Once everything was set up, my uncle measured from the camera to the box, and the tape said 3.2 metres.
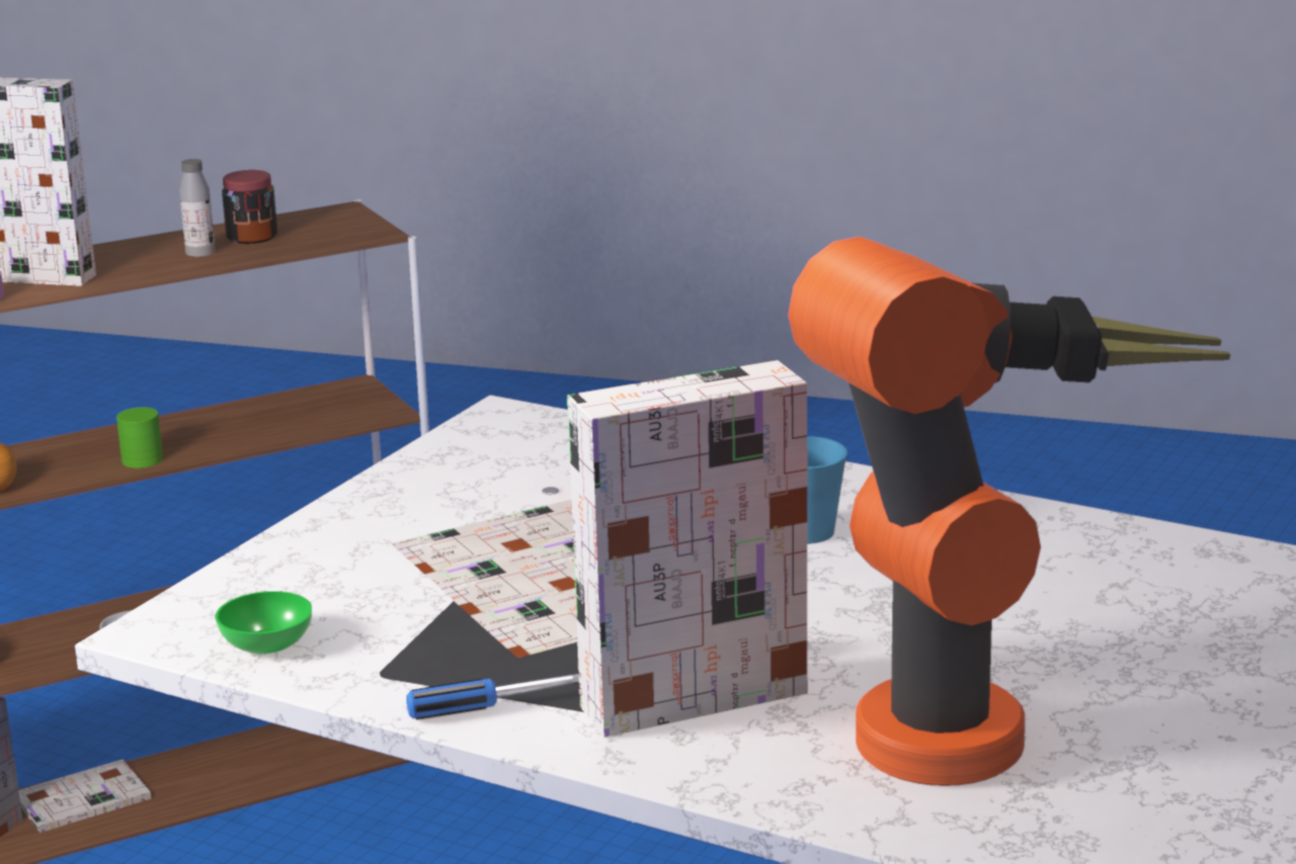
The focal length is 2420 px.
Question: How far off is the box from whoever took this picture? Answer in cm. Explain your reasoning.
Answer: Depth = 320.0 cm (as stated)
There's nothing to calculate: the depth is 320.0 cm.
